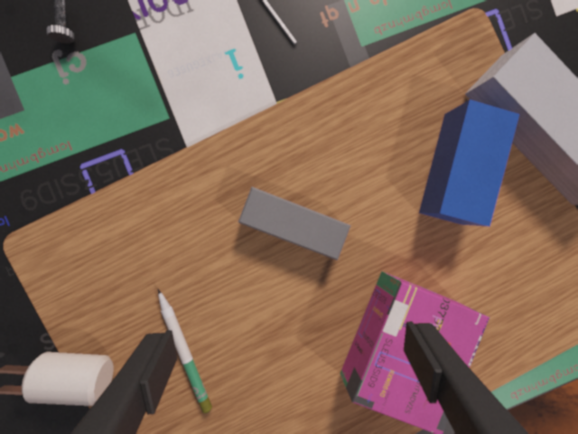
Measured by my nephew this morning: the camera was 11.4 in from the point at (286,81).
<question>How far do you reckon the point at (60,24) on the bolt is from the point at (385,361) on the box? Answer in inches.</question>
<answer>It comes to 14.9 in.</answer>
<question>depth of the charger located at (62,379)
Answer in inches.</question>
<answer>9.7 in from the camera.</answer>
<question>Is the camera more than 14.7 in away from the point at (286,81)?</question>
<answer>No</answer>
